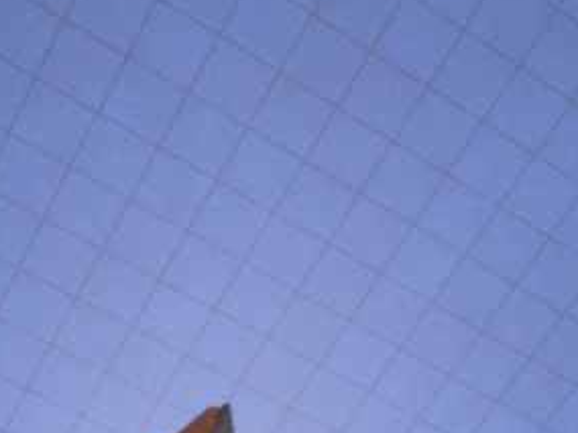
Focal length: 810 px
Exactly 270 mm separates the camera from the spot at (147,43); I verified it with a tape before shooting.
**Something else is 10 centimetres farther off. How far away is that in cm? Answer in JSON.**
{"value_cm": 37}

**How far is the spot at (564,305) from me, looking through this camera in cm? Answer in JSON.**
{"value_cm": 28}

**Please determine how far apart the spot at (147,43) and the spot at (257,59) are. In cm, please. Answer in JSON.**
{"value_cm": 3.5}

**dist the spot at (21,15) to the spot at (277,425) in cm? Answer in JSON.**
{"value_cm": 16.6}

